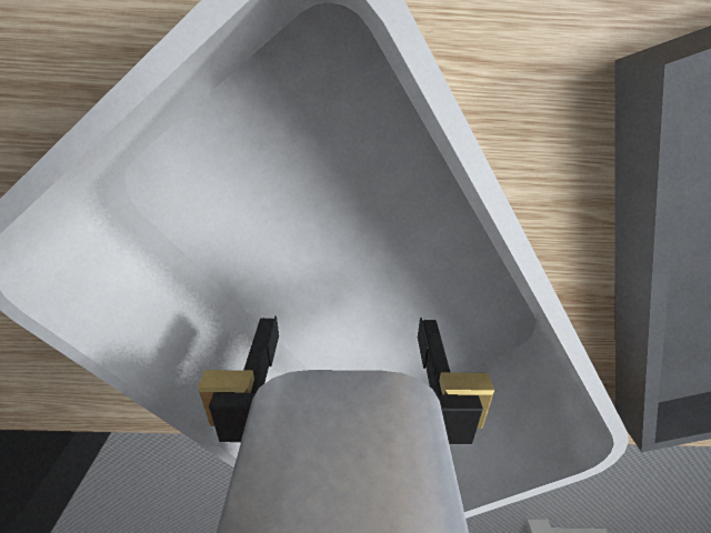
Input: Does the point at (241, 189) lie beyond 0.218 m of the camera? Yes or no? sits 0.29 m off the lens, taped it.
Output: Yes
